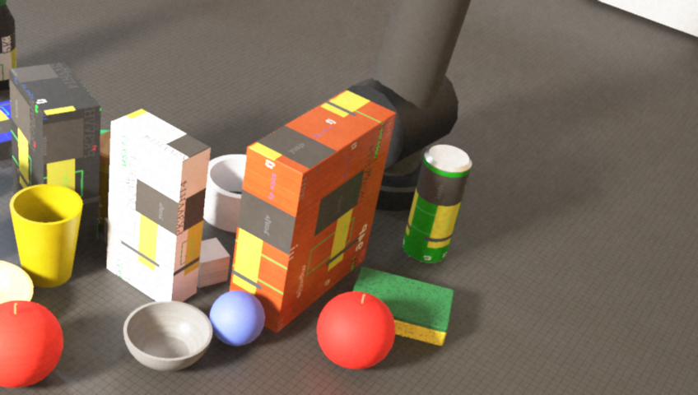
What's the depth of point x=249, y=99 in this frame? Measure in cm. 136.1 centimetres
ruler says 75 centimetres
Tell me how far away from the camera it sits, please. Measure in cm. 75 centimetres
